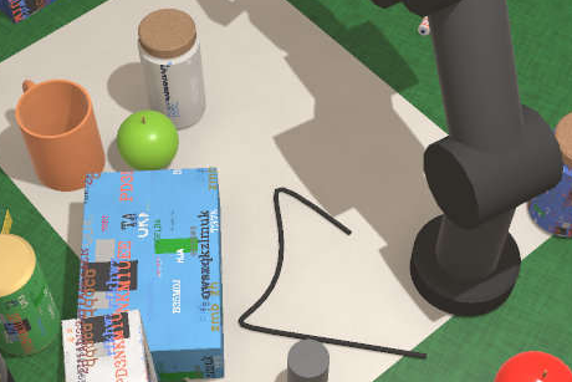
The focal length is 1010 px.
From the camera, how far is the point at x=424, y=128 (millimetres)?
1121
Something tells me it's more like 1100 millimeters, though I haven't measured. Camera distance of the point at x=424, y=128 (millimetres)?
1121
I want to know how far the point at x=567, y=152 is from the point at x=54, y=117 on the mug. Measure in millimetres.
529
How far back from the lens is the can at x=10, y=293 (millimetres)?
867
